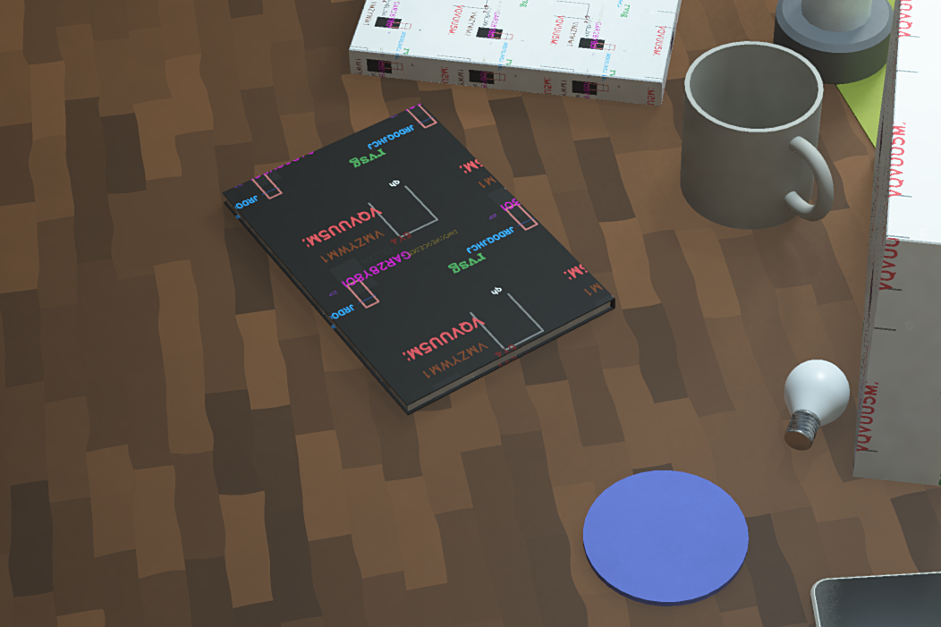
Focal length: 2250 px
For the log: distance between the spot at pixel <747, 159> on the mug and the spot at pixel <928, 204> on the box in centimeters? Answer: 23.5 centimeters
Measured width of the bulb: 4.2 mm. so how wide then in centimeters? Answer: Roughly 4.2 centimeters. The 4.2 mm figure must have the wrong number or unit.
